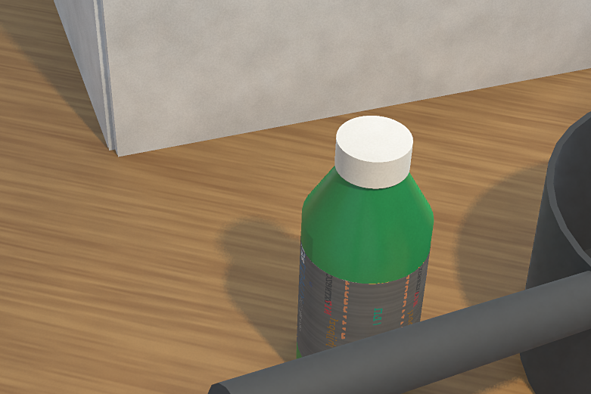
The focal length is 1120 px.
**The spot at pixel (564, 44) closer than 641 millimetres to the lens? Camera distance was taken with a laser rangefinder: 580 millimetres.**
Yes.

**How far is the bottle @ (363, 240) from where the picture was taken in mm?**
368 millimetres.

